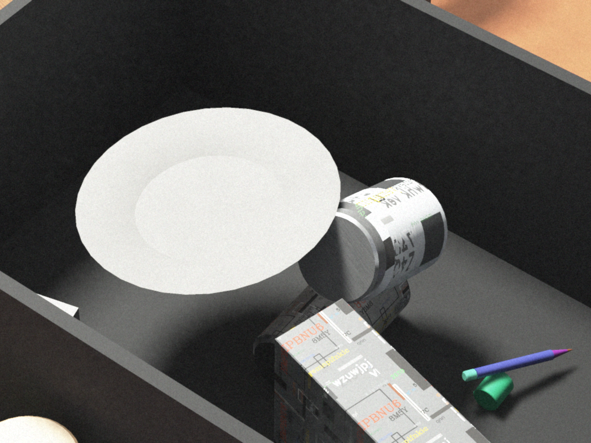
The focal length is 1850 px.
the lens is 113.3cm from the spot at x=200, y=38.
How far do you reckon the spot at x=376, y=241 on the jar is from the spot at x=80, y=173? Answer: 25.6cm
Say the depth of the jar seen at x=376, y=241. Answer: 93.5cm
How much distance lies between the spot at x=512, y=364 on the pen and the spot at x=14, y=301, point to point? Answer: 29.2cm
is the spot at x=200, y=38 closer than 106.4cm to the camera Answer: Nope
